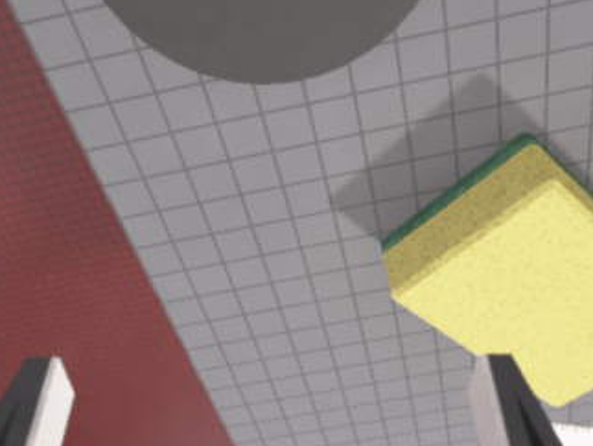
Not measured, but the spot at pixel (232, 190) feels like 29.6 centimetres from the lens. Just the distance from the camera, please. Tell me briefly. Depth: 22.7 centimetres.
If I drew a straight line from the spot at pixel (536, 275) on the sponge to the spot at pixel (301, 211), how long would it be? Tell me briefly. About 8 centimetres.
